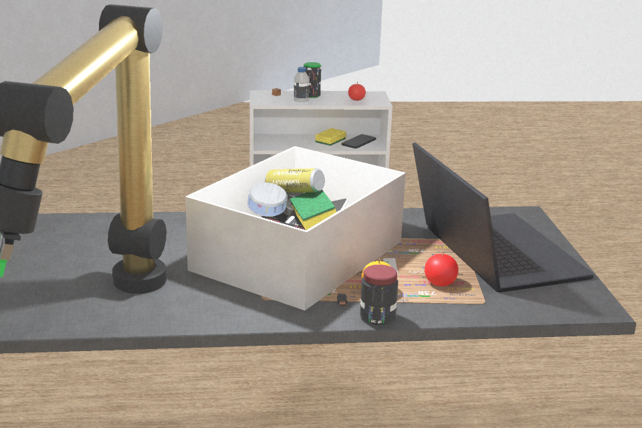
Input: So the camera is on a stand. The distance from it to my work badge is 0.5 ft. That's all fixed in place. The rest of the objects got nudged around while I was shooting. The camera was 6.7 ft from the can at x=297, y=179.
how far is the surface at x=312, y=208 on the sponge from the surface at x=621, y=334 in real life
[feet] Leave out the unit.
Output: 2.2
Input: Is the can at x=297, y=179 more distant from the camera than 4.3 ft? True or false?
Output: True
